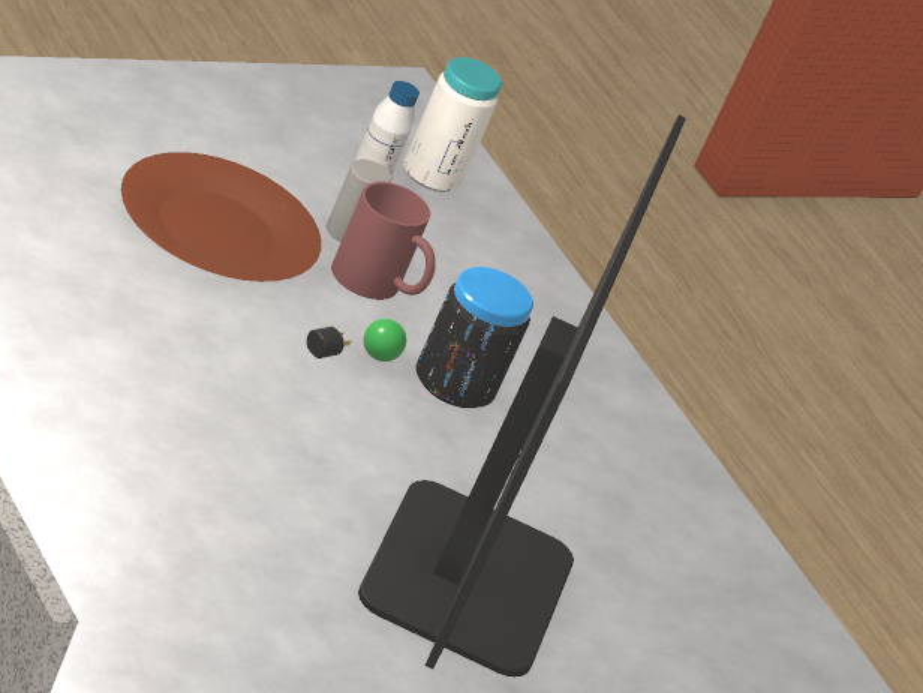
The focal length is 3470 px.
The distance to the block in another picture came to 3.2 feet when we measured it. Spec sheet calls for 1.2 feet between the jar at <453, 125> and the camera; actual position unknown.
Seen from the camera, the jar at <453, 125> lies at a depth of 12.1 feet.
